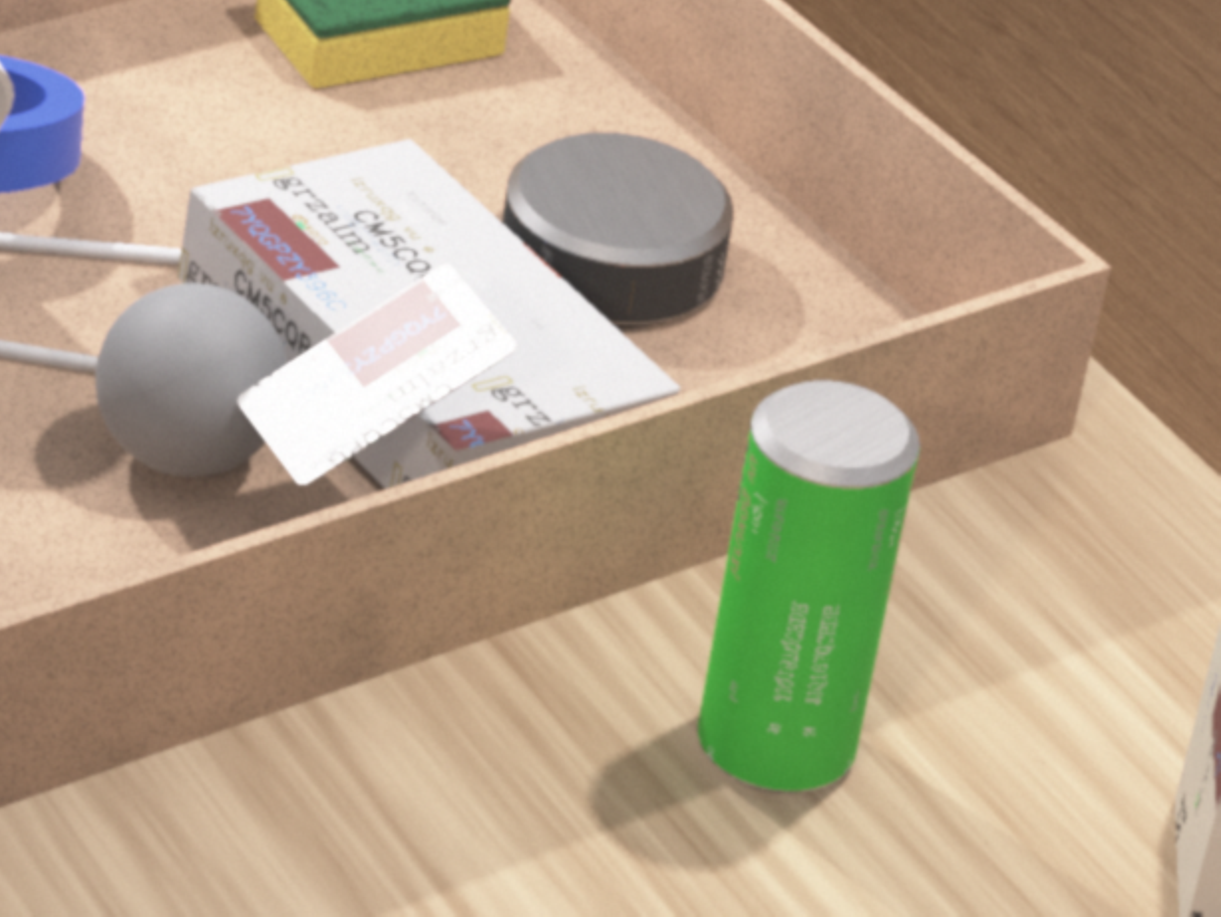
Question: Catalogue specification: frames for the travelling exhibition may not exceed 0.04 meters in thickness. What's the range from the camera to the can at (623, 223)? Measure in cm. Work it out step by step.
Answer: Actual size: about 8.6 cm
Edges: (547, 143), (713, 295)
Size in the image = sqrt((713 - 547)^2 + (295 - 143)^2) = 225 px
Focal length: about 4700 px
Distance from the camera = focal length * actual size / size in the image = 4700 * 8.6 / 225 = 179.6 cm
